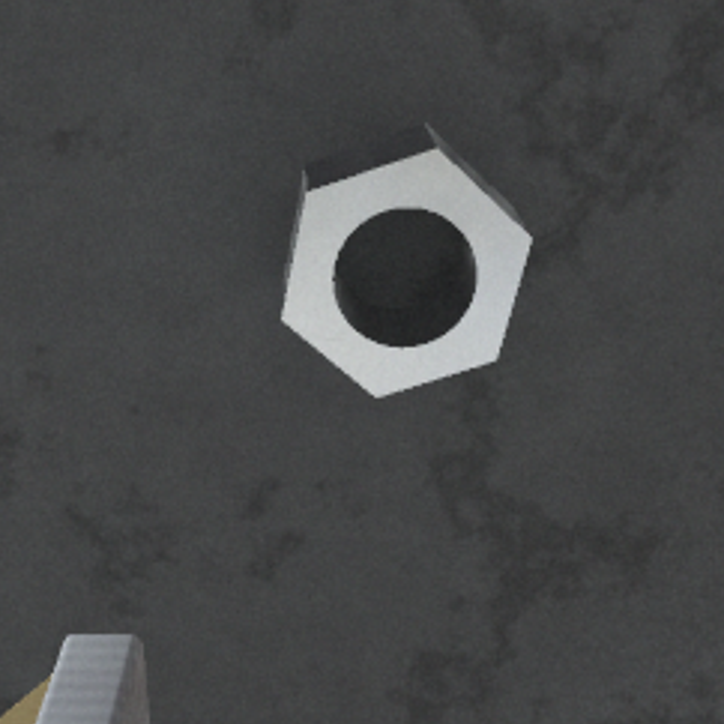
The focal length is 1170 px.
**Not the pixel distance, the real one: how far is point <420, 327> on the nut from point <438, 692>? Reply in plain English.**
Roughly 3.7 inches.

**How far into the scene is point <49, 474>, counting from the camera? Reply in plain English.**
I'd estimate 9.2 inches.

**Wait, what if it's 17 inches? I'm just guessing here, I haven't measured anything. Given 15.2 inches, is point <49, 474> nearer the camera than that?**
Yes

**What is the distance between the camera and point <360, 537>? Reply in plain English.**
Its depth is about 9.6 inches.

